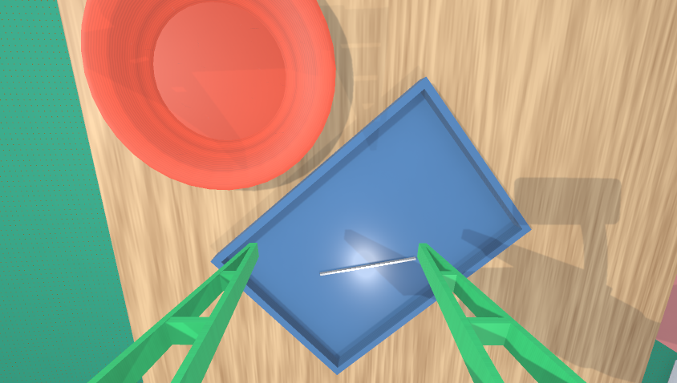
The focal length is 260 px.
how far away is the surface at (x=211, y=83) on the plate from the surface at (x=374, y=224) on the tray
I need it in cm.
The distance from the surface at (x=374, y=224) on the tray to the surface at (x=211, y=83) on the plate is 16.3cm.
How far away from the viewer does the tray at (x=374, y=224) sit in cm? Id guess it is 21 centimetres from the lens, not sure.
The tray at (x=374, y=224) sits 22.1cm from the camera.
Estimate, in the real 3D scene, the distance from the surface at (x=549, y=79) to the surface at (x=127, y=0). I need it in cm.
Straight-line distance, the surface at (x=549, y=79) to the surface at (x=127, y=0): 30.1cm.
